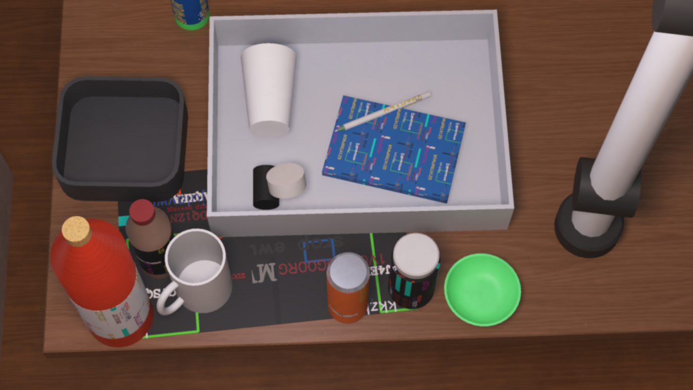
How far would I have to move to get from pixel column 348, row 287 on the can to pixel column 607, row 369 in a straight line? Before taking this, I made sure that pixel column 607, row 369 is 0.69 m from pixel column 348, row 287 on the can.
0.69 m.
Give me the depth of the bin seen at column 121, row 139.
1.34 m.
